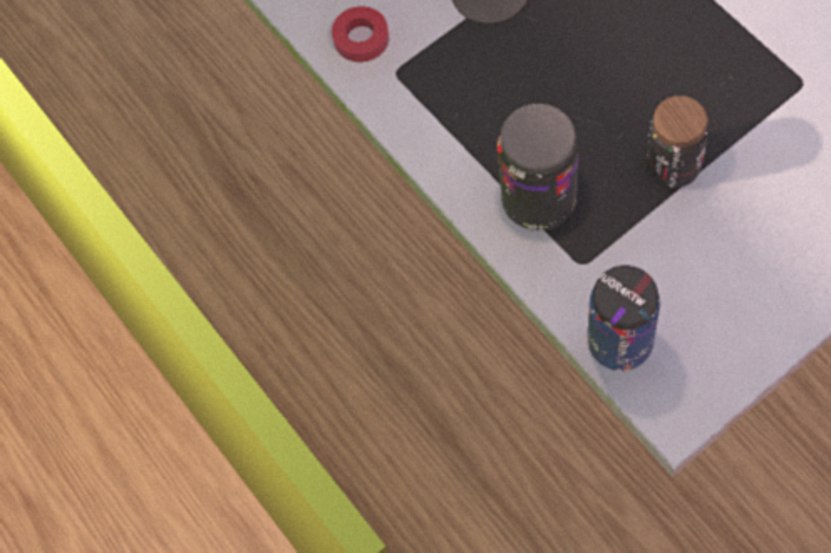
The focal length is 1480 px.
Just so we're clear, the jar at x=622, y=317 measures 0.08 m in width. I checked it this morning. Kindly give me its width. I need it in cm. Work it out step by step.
Physical size ≈ 8.0 cm, as given
No estimate is needed, so the answer is 8.0 cm.
